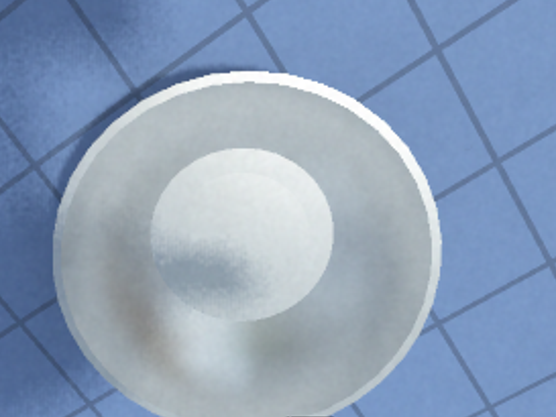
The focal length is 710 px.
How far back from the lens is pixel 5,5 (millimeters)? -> 244
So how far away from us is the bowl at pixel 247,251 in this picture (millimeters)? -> 272
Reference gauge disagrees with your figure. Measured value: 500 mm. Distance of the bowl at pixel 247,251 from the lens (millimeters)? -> 500
